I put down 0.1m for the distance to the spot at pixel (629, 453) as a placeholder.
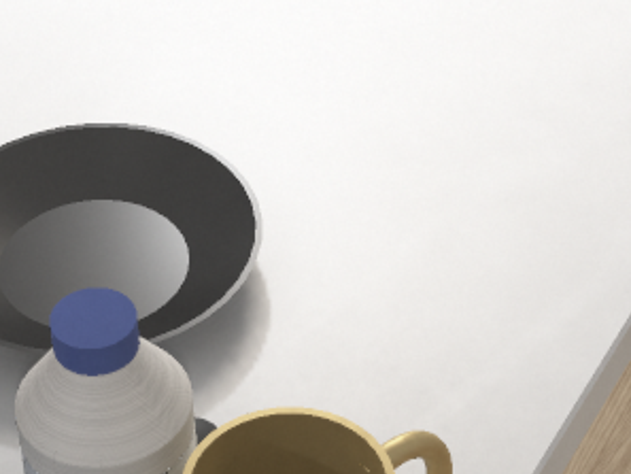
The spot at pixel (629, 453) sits 1.7m from the camera.
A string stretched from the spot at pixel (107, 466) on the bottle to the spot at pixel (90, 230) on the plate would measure 0.24m.
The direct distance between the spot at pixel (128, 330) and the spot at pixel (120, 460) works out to 0.05m.
